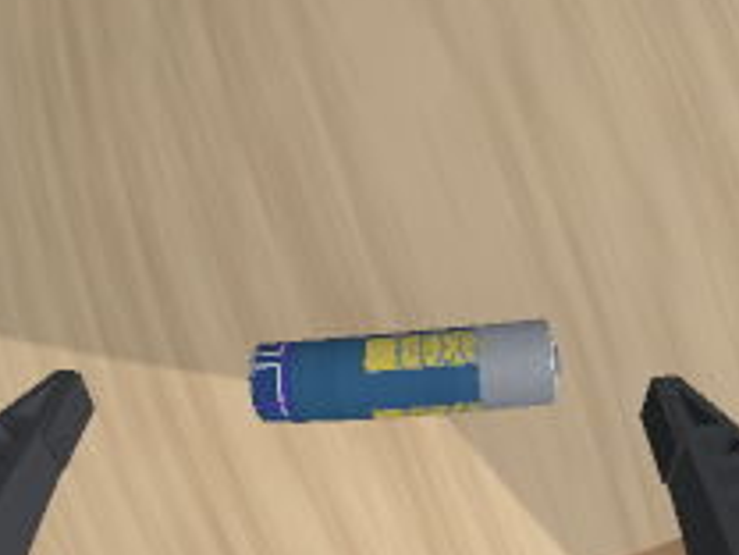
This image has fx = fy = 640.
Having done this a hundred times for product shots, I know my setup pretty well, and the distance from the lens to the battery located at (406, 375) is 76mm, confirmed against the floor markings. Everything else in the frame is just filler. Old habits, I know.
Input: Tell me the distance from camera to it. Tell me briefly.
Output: 76mm from the camera.
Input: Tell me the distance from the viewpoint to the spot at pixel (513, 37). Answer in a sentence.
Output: The depth is 82mm.
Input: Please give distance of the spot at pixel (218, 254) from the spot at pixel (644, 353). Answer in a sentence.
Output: I get 61mm.
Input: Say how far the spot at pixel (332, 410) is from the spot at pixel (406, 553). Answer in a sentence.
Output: It comes to 27mm.
